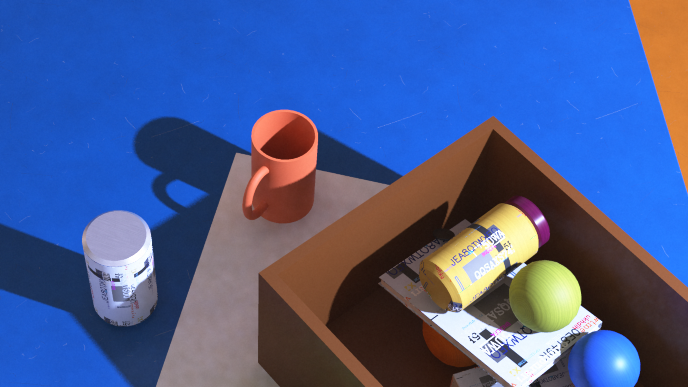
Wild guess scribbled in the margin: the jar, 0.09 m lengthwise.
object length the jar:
0.14 m
